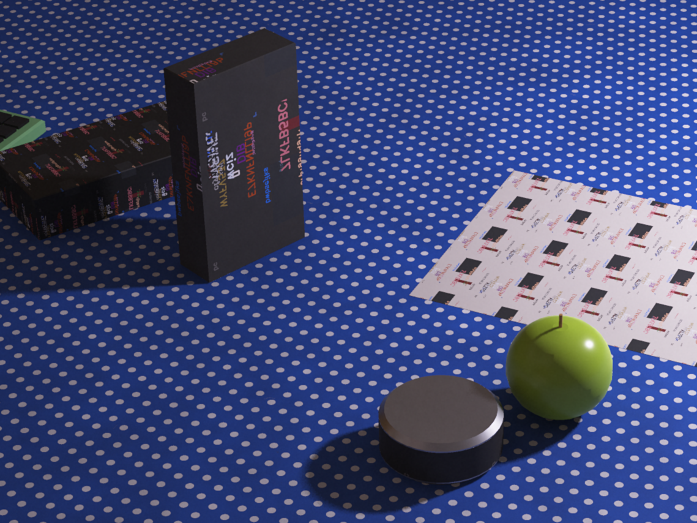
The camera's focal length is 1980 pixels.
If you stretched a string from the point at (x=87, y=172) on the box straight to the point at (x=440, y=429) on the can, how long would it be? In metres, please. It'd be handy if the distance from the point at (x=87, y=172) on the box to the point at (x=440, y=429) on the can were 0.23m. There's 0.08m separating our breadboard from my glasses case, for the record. Approx. 0.45m
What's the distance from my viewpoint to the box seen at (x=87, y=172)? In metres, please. Approx. 1.62m
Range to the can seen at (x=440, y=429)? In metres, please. Approx. 1.32m
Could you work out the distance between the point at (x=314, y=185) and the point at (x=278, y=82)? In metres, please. Approx. 0.18m
